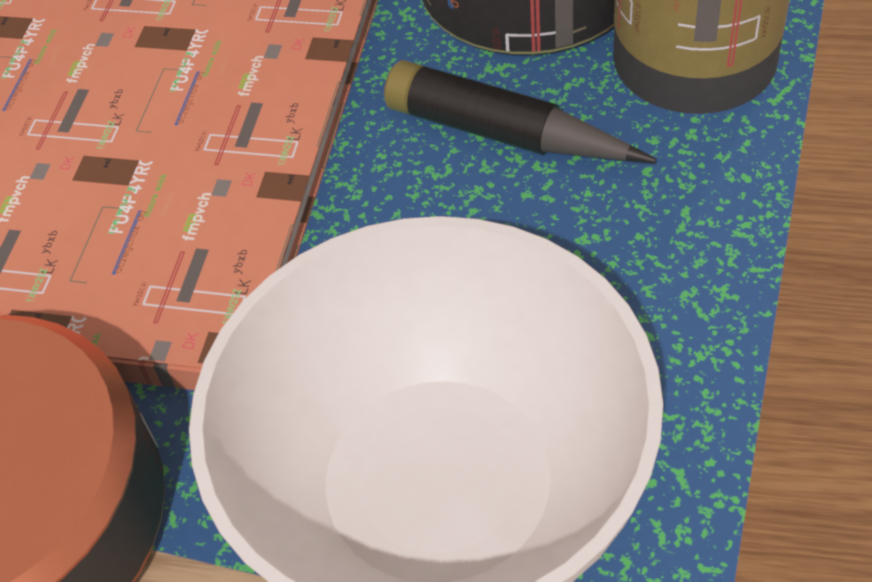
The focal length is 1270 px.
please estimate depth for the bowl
About 32.6 cm.

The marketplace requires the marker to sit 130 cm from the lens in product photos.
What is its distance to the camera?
Its depth is about 37.2 cm.

